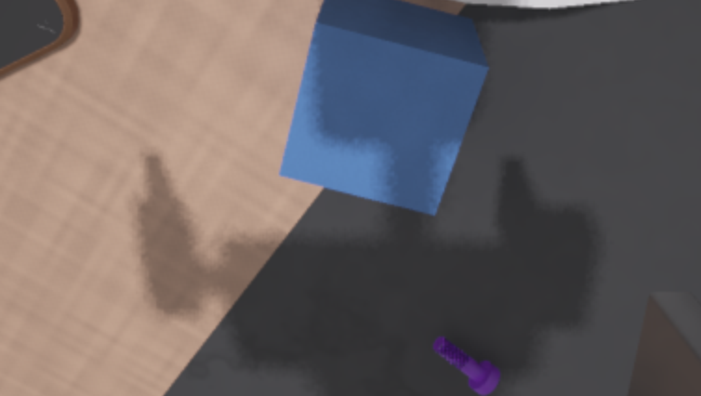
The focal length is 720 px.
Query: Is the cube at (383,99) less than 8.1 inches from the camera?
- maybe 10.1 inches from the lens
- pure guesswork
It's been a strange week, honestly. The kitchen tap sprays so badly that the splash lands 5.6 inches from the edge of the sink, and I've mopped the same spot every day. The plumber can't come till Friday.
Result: Yes.
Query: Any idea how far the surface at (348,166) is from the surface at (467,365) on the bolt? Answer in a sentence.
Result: It's about 4.3 inches.
